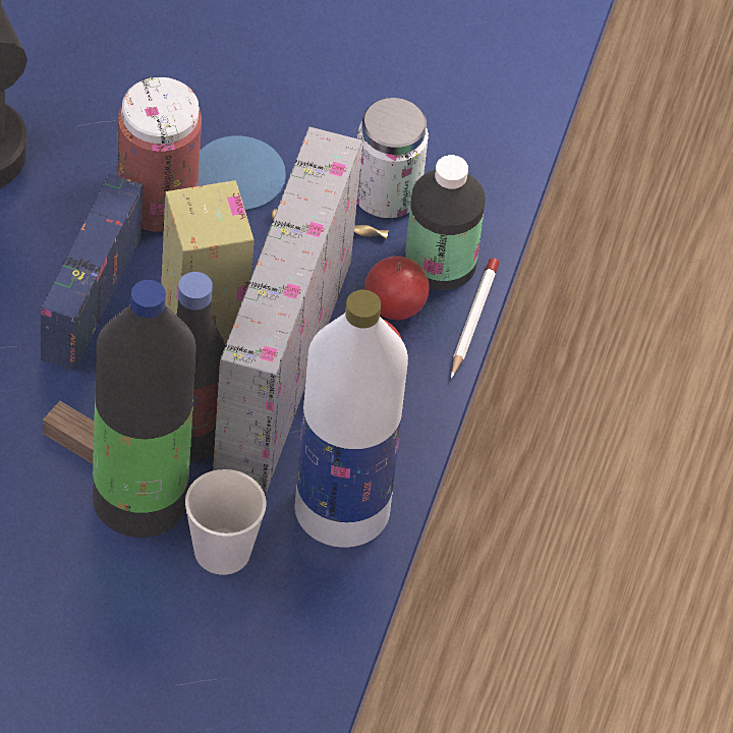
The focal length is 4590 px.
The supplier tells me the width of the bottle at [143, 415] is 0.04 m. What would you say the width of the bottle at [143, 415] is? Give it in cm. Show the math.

True span = 4.0 cm (your figure)
So the width is 4.0 cm.
